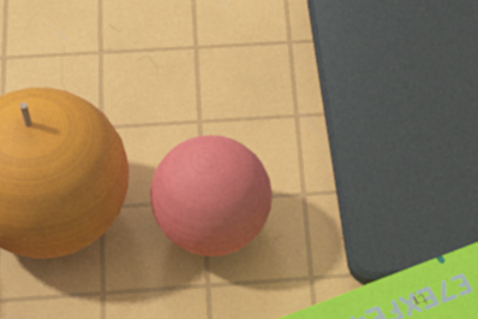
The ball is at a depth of 20.8 inches.
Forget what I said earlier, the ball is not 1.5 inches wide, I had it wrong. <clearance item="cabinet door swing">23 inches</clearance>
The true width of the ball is 1.6 inches.
